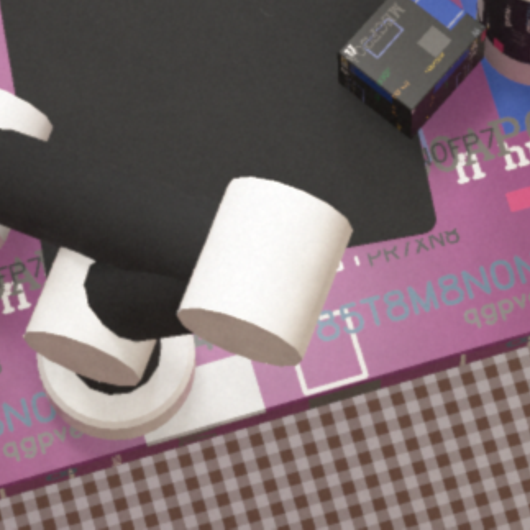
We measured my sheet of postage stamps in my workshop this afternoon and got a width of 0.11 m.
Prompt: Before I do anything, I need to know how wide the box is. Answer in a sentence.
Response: The true width of the box is 0.09 m.

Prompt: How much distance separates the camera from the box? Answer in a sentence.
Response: The depth of the box is 2.95 m.

